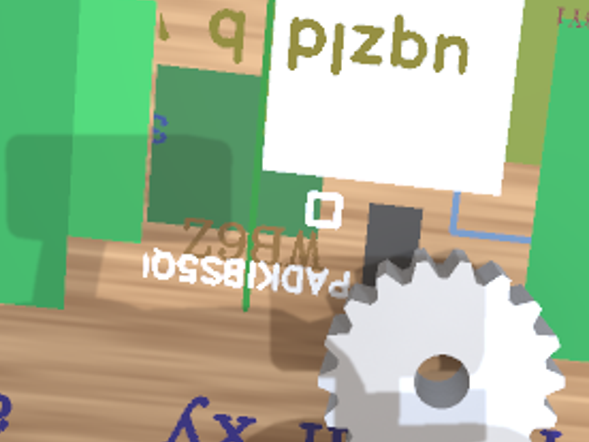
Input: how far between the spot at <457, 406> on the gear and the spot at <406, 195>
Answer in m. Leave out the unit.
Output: 0.057
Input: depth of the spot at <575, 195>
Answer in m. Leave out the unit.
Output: 0.198
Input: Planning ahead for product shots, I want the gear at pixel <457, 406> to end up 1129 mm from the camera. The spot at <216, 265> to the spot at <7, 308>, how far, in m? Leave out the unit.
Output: 0.057
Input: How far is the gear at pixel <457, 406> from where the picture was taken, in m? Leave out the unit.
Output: 0.187
